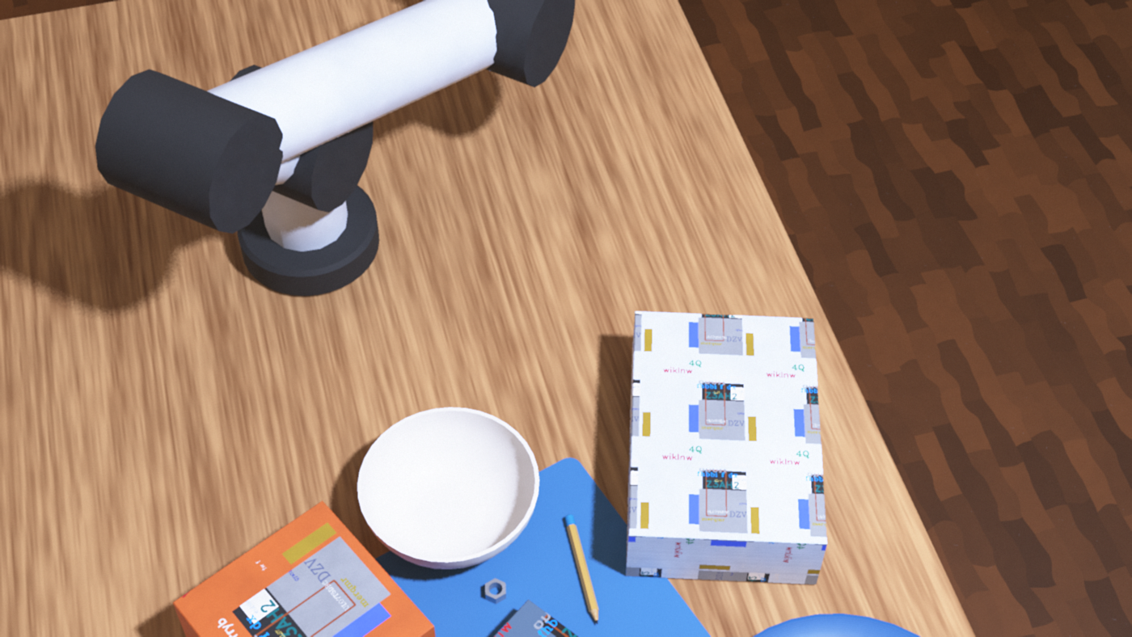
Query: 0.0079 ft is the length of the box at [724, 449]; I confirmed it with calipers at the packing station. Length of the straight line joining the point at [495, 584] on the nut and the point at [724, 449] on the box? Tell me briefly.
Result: I'd say 0.7 ft.
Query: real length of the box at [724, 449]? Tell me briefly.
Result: I think there's been a mix-up: it looks like 0.7 ft, not 0.0079 ft.
